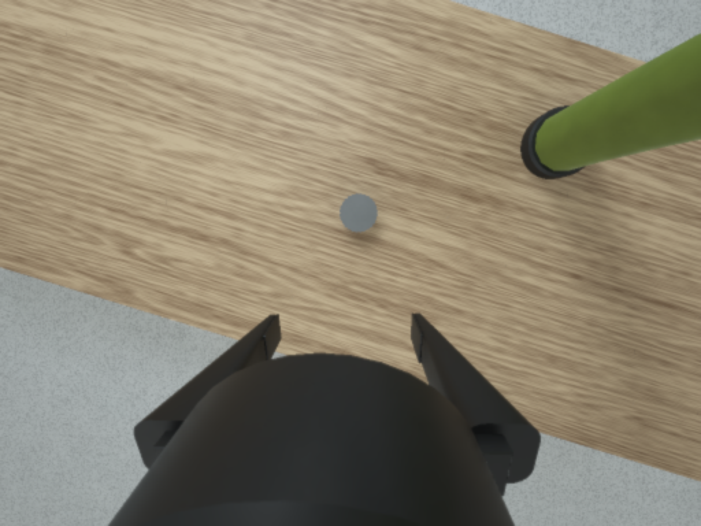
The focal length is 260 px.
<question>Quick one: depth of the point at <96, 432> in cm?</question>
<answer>About 141.9 centimeters.</answer>
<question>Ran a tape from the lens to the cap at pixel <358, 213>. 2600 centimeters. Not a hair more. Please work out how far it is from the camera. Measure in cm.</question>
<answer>2600 centimeters can't be right. It looks like about 35.8 centimeters.</answer>
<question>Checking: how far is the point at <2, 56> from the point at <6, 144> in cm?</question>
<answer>About 11.9 centimeters.</answer>
